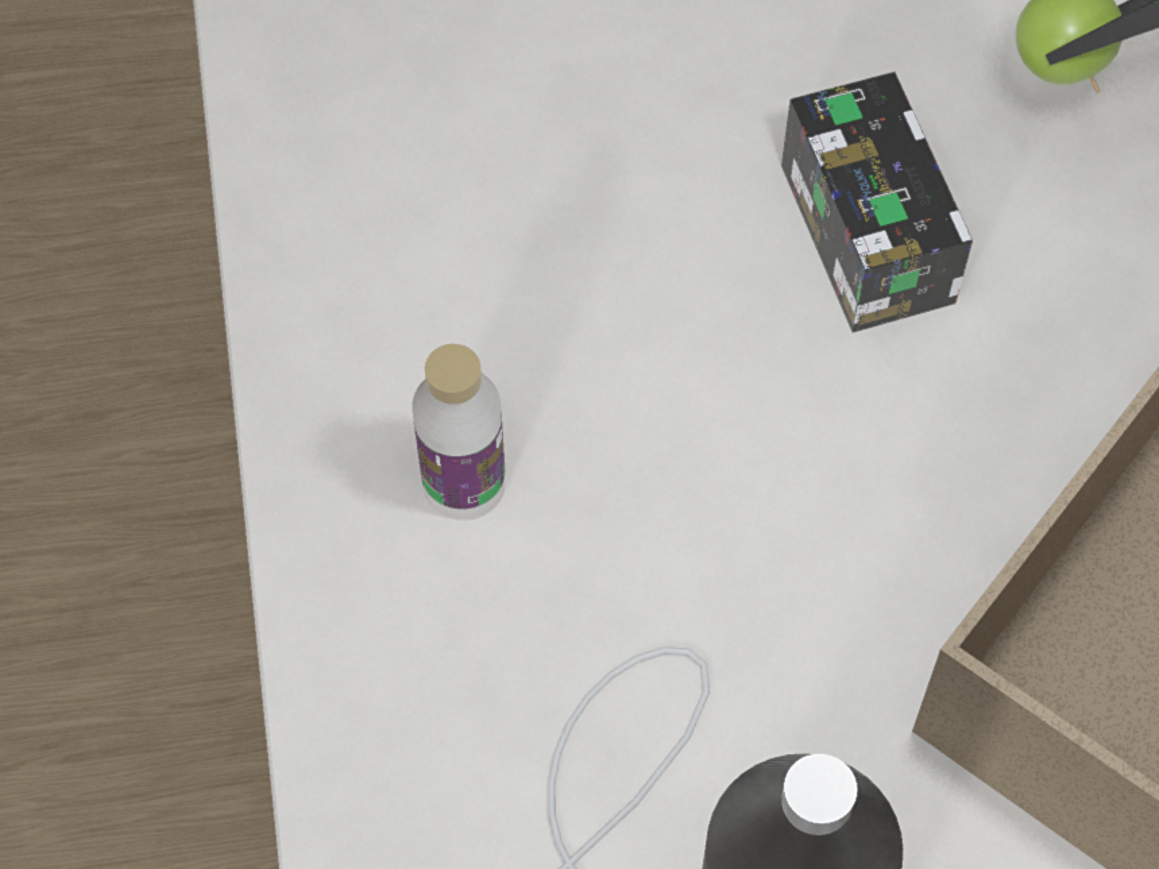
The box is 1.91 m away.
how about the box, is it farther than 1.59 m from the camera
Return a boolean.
true
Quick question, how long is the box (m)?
0.2
